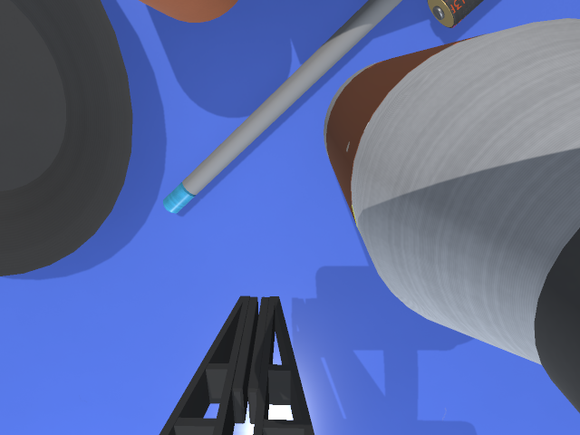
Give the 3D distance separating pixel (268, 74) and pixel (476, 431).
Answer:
Approximately 22.3 centimetres.
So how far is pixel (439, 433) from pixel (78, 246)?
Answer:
My estimate is 21.6 centimetres.
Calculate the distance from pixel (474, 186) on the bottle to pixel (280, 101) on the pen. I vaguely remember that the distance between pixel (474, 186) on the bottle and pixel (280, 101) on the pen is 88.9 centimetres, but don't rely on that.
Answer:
It's about 10.2 centimetres.
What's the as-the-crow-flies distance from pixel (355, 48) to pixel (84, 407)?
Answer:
Roughly 23.4 centimetres in a straight line.
